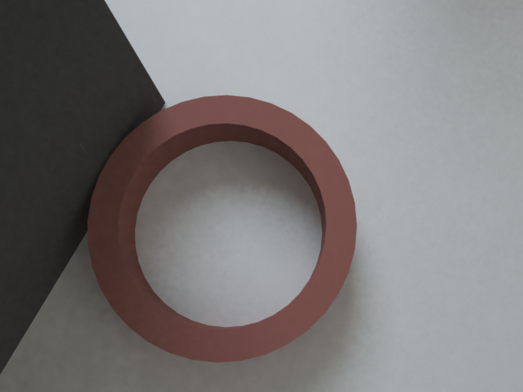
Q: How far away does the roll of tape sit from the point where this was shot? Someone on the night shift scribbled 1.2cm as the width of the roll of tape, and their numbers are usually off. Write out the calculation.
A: True size ≈ 9.8 cm
Edges: (126, 324), (317, 133)
Size in pixels = sqrt((317 - 126)^2 + (324 - 133)^2) = 270 px
Focal length ≈ 580 px
Depth = focal length * true size / size in pixels = 580 * 9.8 / 270 = 21.1 cm
